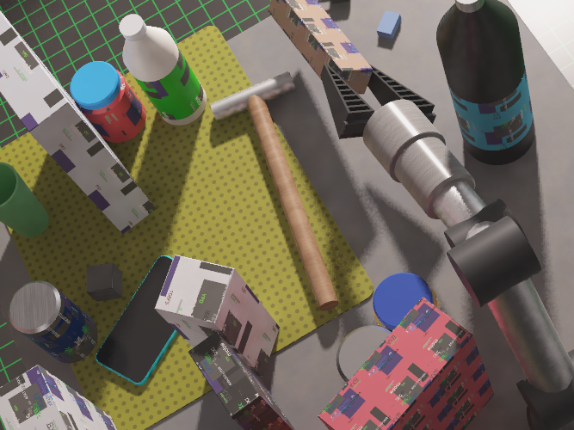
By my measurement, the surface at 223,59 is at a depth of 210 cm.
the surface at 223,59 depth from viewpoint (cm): 210
